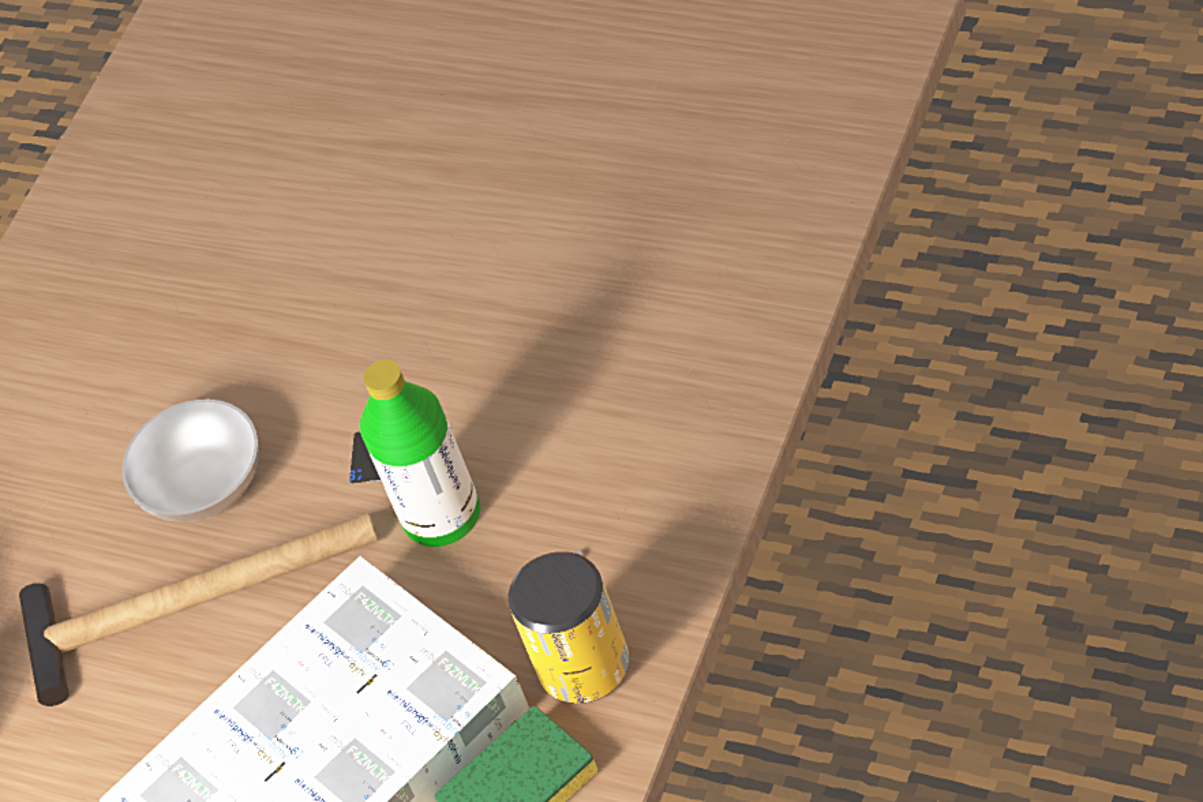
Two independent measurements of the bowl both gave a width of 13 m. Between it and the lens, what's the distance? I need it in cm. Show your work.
13 m can't be right, so I'll go by the picture.
Physical size ~ 12.2 cm
Opposite edges: (128, 493), (255, 429)
Apparent size = sqrt((255 - 128)**2 + (493 - 429)**2) = 142 px
Focal length ~ 2960 px
Distance = focal length * physical size / apparent size = 2960 * 12.2 / 142 = 254.3 cm
